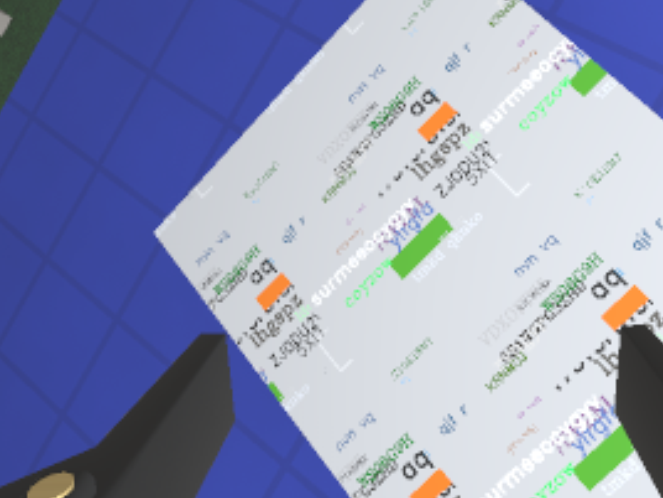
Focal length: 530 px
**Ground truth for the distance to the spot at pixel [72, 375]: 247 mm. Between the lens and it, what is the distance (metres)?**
0.247 m

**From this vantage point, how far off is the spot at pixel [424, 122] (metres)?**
0.147 m

